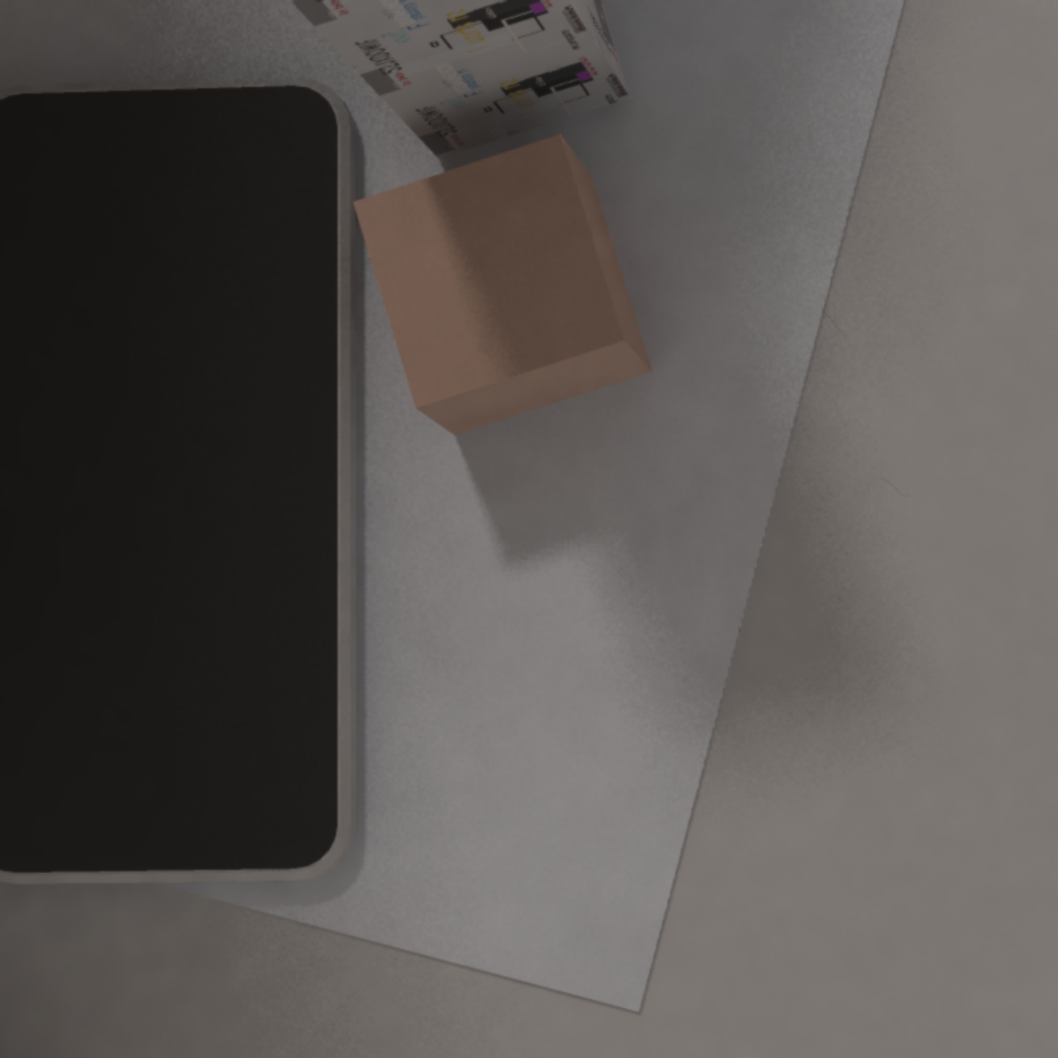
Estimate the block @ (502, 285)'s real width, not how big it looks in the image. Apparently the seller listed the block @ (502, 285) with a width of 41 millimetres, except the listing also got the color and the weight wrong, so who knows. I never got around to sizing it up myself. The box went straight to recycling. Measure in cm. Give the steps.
Distance from the camera ~ 70.2 cm
Endpoints: (391, 322), (615, 250)
Size in pixels = sqrt((615 - 391)**2 + (322 - 250)**2) = 235 px
Focal length ~ 3990 px
Real size = distance from the camera * size in pixels / focal length = 70.2 * 235 / 3990 = 4.1 cm
